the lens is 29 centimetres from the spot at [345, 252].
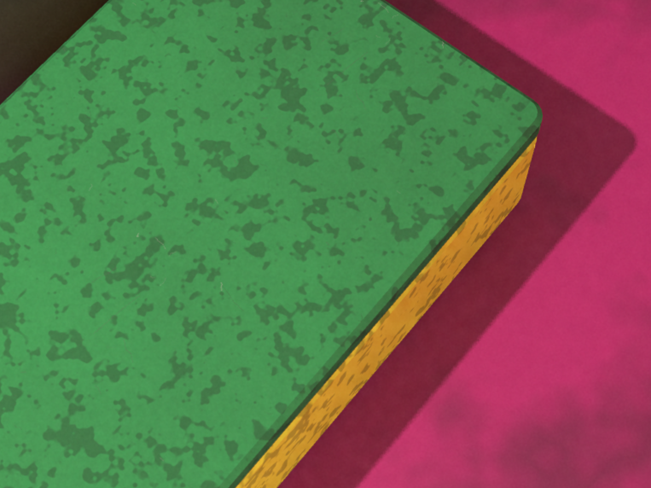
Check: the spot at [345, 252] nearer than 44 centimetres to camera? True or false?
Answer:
True.
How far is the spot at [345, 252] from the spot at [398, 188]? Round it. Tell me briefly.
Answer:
The Euclidean distance from the spot at [345, 252] to the spot at [398, 188] measures 2 centimetres.
